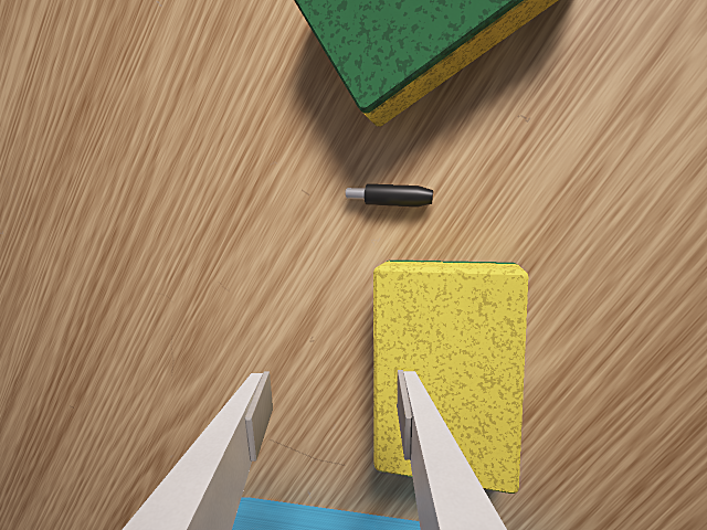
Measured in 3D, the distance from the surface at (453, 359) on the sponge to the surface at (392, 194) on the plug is 8 cm.
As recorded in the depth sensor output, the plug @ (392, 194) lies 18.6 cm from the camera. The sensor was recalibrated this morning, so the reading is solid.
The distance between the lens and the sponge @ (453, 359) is 16.9 cm.
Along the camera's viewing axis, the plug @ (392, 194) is 18.6 cm out.
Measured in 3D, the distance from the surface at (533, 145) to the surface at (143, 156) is 21.6 cm.
